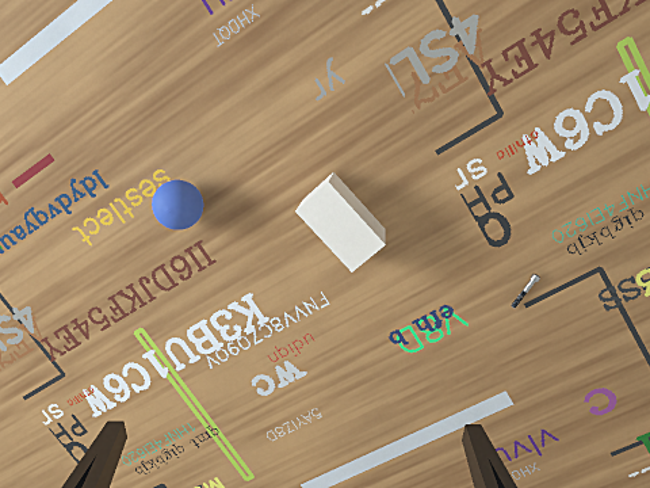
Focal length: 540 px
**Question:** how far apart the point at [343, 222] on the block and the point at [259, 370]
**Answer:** 11.5 centimeters

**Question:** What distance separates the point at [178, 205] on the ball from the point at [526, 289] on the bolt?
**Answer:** 18.5 centimeters

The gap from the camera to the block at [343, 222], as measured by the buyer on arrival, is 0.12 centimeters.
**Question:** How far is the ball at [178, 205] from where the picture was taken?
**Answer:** 27.2 centimeters

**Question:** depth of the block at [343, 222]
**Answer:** I think there's been a mix-up: it looks like 26.2 centimeters, not 0.12 centimeters.

